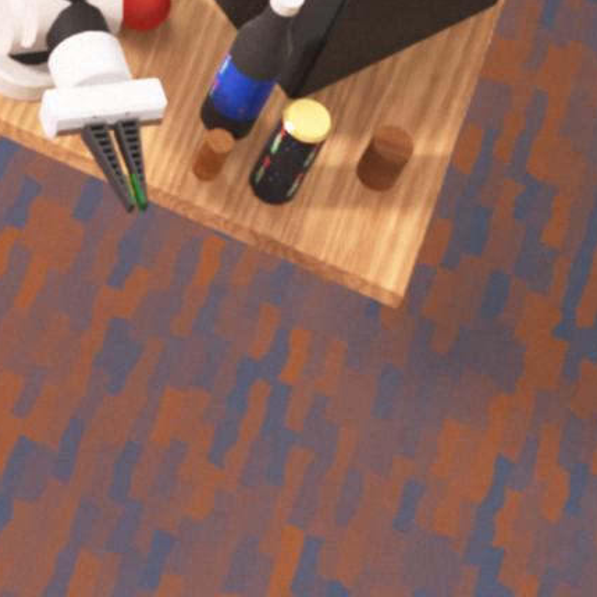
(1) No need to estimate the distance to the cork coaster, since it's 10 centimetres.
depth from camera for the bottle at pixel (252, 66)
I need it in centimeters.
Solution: 346 centimetres
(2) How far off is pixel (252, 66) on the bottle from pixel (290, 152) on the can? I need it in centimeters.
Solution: 10 centimetres
